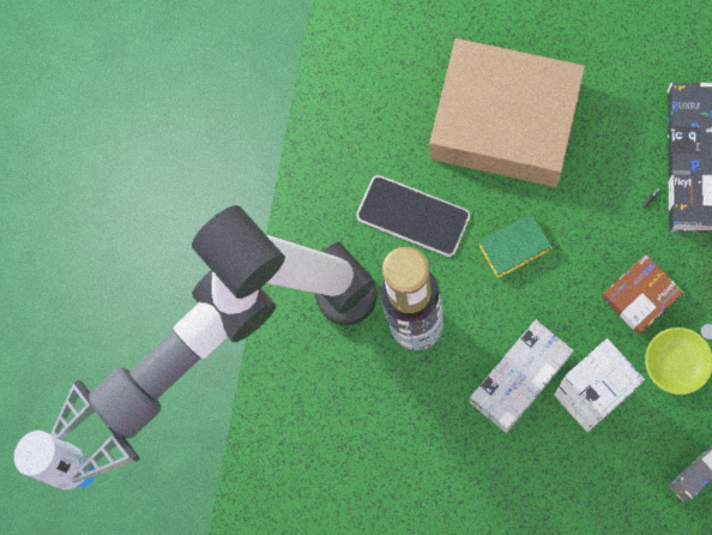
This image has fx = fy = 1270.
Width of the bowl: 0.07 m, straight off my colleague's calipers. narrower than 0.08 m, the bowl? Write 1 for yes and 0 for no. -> 1
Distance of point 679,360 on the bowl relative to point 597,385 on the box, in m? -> Straight line: 0.18 m.
